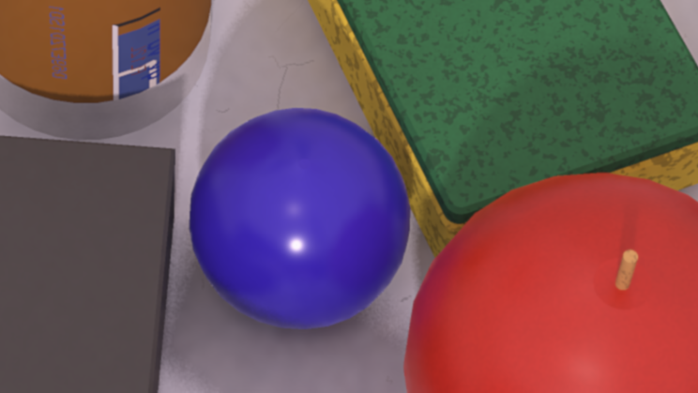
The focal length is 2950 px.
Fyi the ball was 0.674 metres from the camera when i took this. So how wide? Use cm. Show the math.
Depth ≈ 67.4 cm, as given
Opposite edges: (189, 218), (409, 218)
Size in the image = 409 − 189 = 220 px
True size = depth × size in the image ÷ focal length = 67.4 × 220 ÷ 2950 = 5.0 cm
